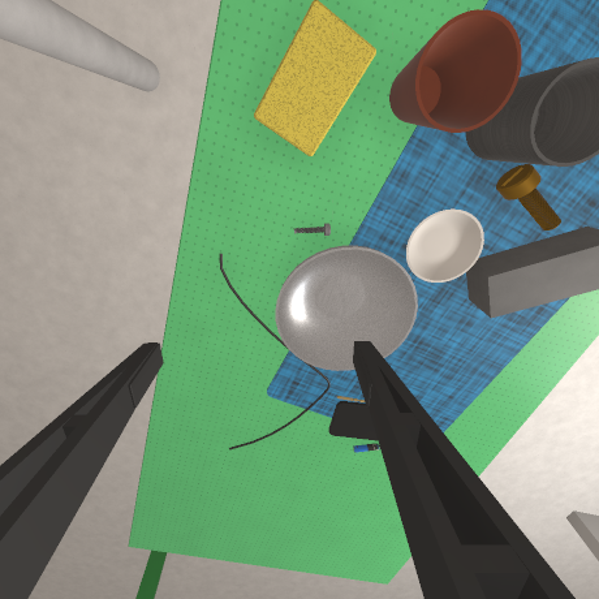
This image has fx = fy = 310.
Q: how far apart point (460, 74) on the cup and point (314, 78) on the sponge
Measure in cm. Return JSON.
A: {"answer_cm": 14}
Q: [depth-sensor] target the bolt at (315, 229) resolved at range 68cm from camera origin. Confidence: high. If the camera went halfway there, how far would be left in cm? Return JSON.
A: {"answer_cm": 34}
